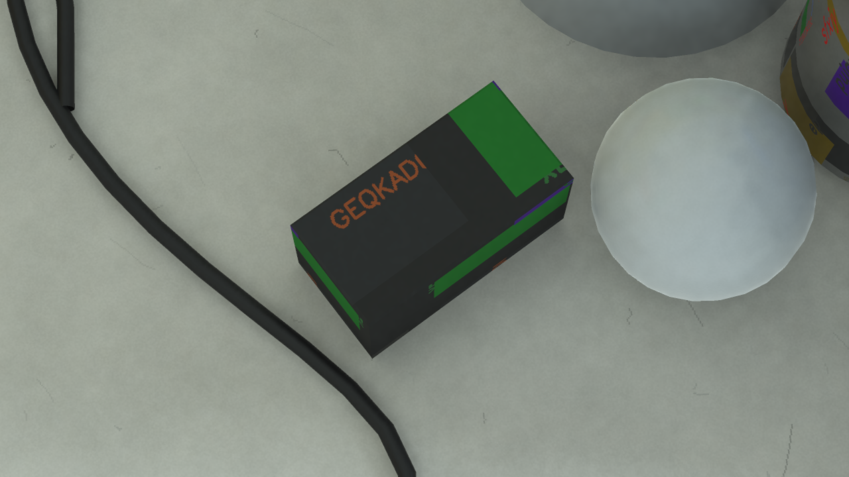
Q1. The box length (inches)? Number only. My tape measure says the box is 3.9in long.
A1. 3.9

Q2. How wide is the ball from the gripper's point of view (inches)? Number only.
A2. 3.1

